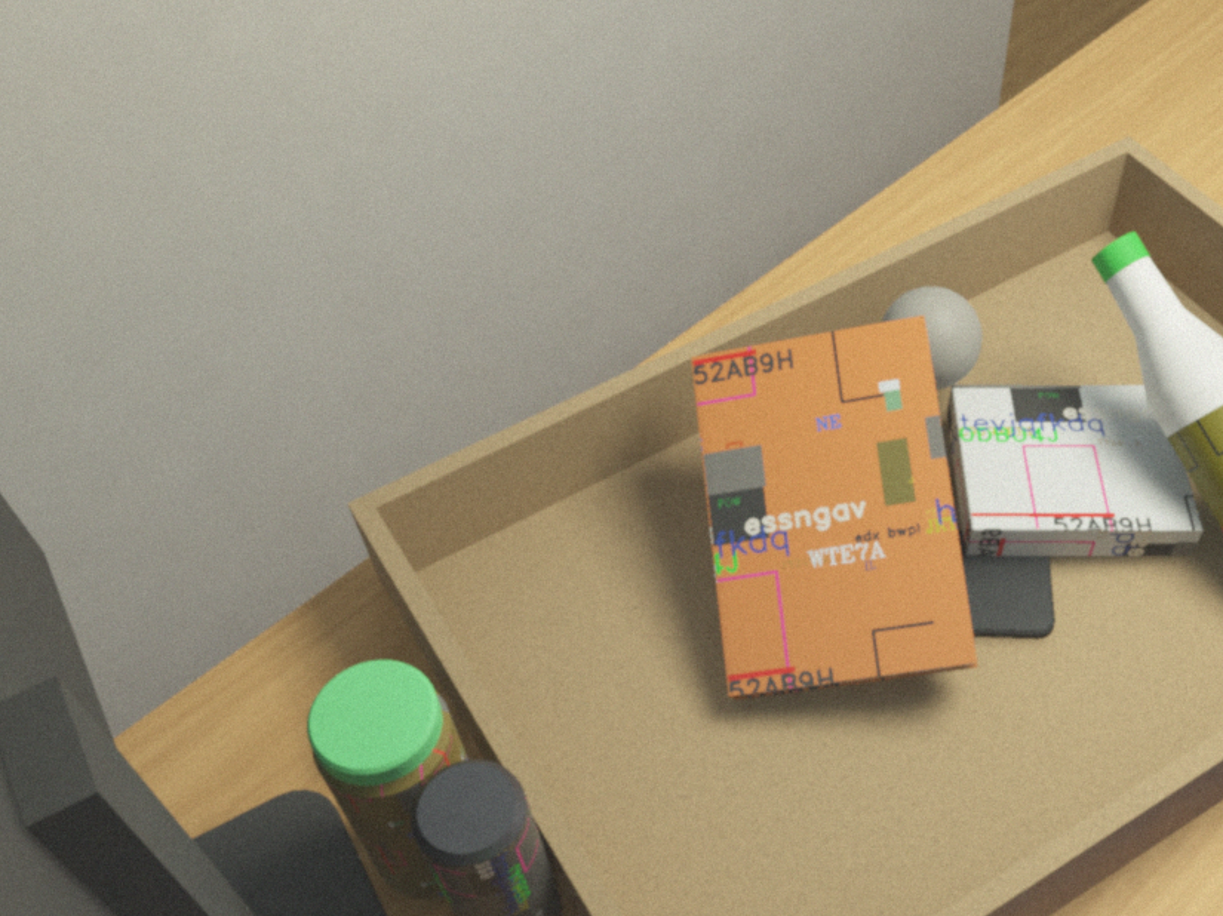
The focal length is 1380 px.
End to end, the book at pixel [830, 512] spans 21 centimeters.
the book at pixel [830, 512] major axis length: 21 centimeters.
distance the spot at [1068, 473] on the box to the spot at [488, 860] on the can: 44.7 centimeters.
